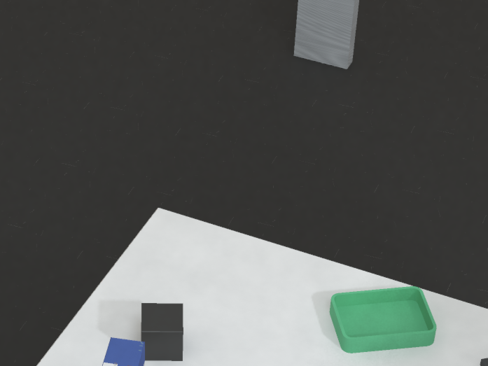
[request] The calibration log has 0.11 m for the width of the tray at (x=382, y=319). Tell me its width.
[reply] 0.11 m
